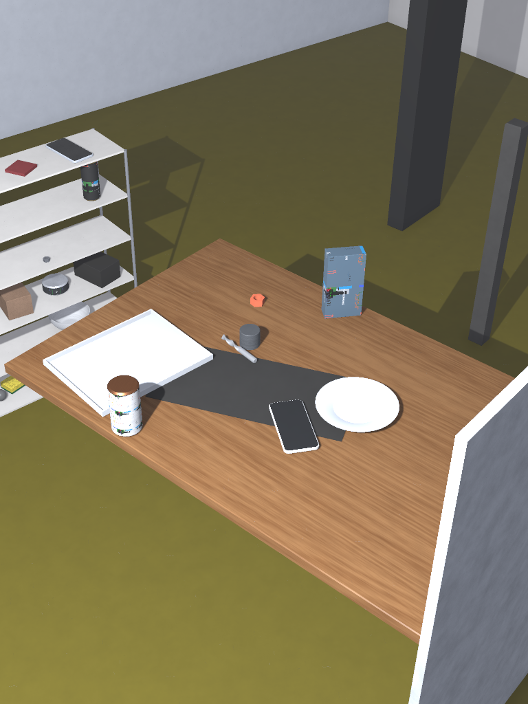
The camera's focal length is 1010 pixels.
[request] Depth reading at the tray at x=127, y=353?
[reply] 2.36 metres.
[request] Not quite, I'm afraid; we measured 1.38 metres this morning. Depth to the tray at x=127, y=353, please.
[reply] 1.38 metres.
